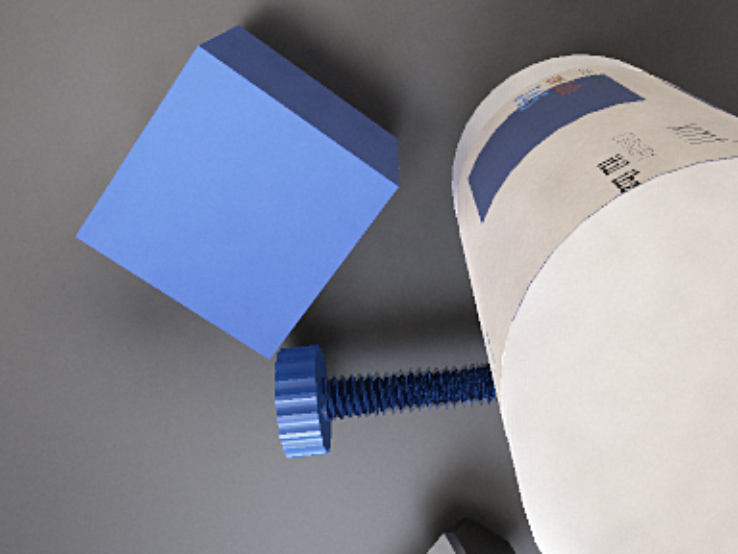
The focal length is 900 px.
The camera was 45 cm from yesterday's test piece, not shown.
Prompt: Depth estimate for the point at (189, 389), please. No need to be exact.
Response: Roughly 17 cm.

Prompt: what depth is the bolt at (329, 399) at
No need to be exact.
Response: Close to 16 cm.

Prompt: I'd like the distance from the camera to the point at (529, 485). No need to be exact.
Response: I'd say 7 cm.

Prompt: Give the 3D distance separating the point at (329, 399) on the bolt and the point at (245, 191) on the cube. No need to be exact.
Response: ~5 cm

